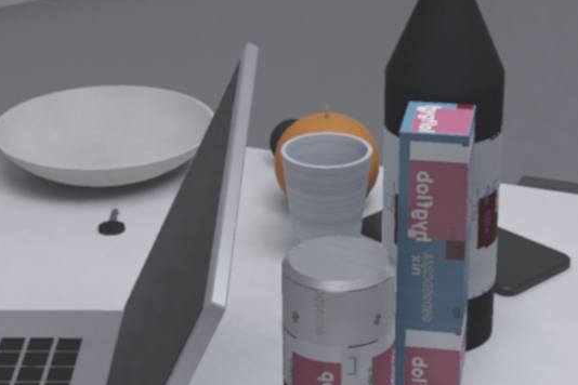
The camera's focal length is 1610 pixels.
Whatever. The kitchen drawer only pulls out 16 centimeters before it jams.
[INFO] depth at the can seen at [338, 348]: 91.2 centimeters.
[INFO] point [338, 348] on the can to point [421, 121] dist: 14.8 centimeters.
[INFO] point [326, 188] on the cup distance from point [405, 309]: 17.8 centimeters.
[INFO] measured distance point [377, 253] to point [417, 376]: 12 centimeters.
